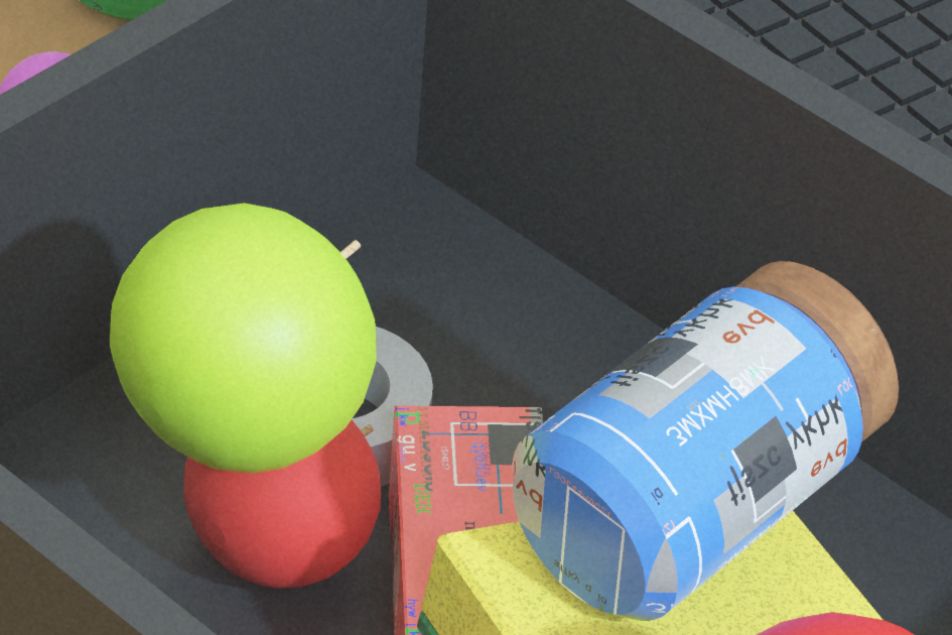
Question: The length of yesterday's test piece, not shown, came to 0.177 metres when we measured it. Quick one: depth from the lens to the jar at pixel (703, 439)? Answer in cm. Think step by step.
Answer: True size: about 11.1 cm
Edge pixels: (545, 566), (862, 306)
Size in pixels = sqrt((862 - 545)^2 + (566 - 306)^2) = 410 px
Focal length: about 3420 px
Distance from the camera = focal length * true size / size in pixels = 3420 * 11.1 / 410 = 92.6 cm
